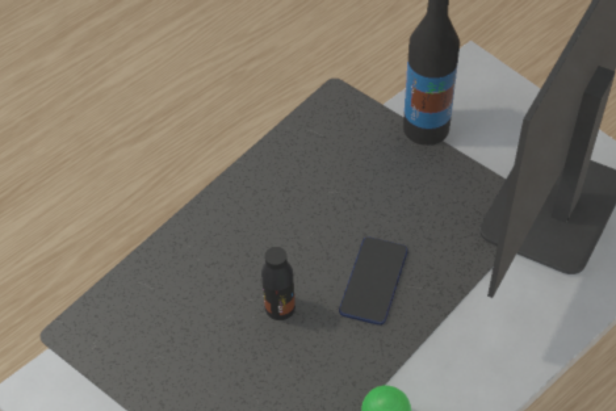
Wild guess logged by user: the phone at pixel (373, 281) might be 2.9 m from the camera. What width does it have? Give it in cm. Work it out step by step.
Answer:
Depth ~ 163.1 cm
Edges: (351, 273), (395, 288)
Apparent span = sqrt((395 - 351)**2 + (288 - 273)**2) = 46 px
Focal length ~ 1110 px
Real span = depth * apparent span / focal length = 163.1 * 46 / 1110 = 6.8 cm
